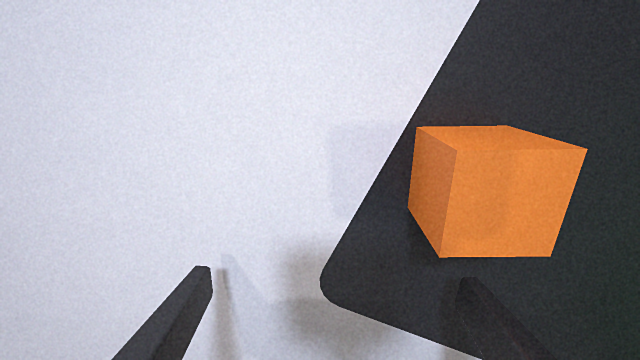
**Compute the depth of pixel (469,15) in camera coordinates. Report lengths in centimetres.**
9.6 cm

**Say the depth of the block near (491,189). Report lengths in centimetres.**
8 cm

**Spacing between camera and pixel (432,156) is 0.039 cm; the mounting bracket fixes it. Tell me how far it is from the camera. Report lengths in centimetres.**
About 9.4 cm, going by the photo. Is 0.039 cm a typo?

